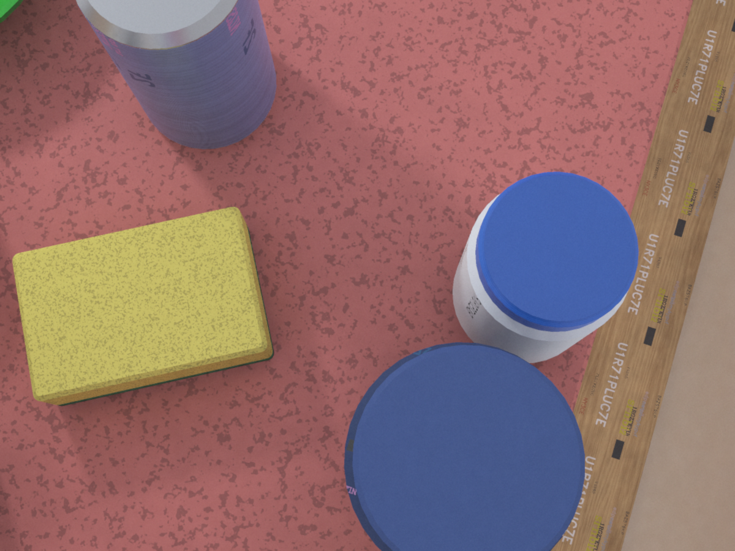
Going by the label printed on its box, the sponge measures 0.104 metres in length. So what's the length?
0.104 metres

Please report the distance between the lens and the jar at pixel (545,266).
around 0.368 metres

